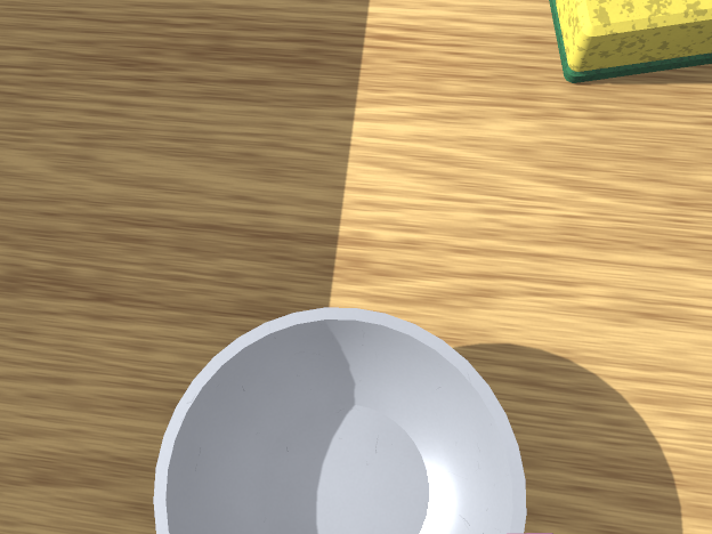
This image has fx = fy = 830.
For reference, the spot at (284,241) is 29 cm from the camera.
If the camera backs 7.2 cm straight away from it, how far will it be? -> 36.2 cm
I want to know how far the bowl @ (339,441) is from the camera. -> approximately 26.7 cm
